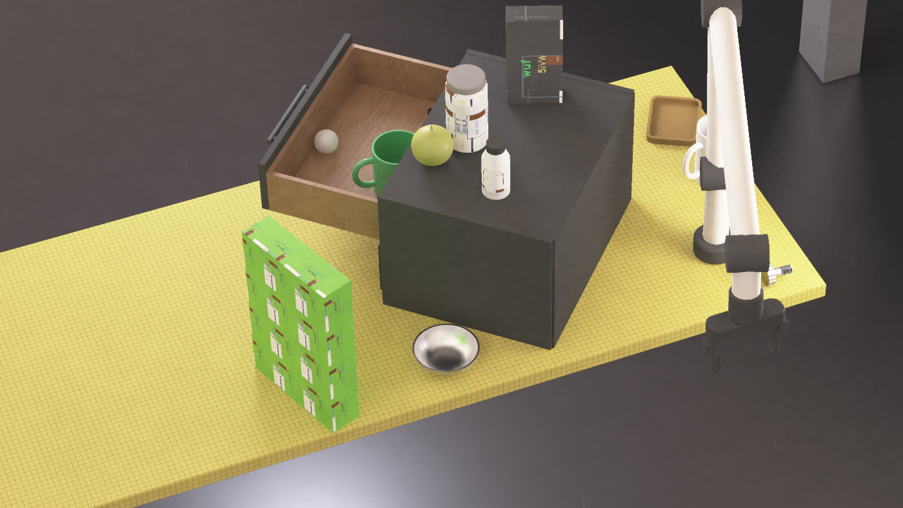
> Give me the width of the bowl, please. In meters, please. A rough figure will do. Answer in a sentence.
I'd say 0.1 m.
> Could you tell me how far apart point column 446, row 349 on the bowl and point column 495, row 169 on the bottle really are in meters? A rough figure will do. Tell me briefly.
Estimated: 0.3 m.
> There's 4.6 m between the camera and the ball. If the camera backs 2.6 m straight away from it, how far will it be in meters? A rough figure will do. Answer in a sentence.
That comes to 7.2 m.
